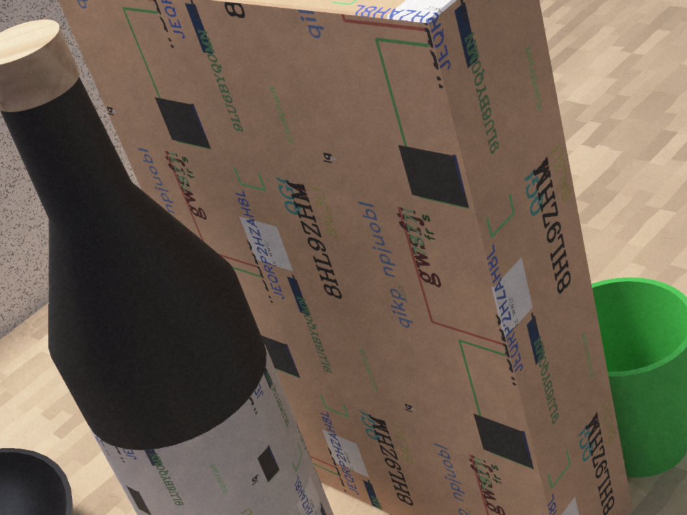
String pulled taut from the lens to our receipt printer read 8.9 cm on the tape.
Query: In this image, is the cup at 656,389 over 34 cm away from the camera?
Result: Yes.
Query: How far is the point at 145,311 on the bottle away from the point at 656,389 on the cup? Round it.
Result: 23 cm.
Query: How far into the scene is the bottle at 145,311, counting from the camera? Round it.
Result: 41 cm.
